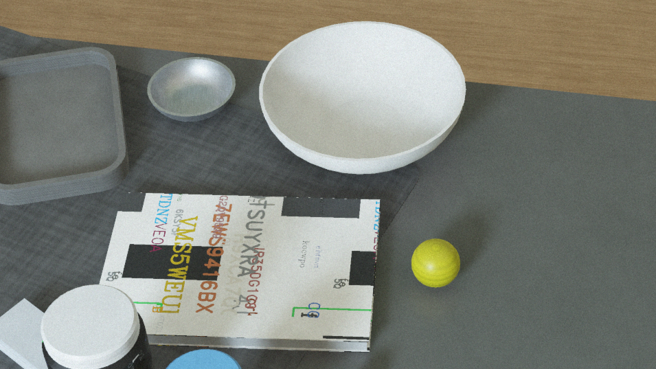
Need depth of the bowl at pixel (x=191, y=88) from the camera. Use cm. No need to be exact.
roughly 129 centimetres
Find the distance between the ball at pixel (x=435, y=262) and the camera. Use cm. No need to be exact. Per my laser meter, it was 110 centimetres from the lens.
110 centimetres
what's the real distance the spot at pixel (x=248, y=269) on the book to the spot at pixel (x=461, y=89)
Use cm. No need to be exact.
roughly 26 centimetres
